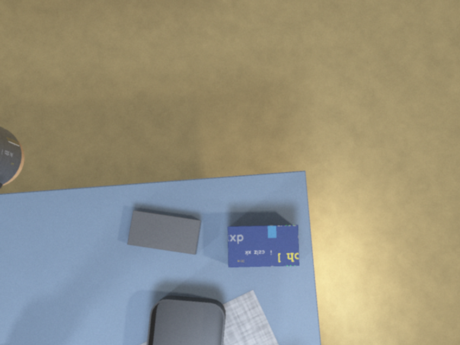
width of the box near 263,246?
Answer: 65 mm
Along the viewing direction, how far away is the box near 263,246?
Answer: 904 mm
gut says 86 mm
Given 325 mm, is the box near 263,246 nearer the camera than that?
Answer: no
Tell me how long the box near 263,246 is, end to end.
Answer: 114 mm
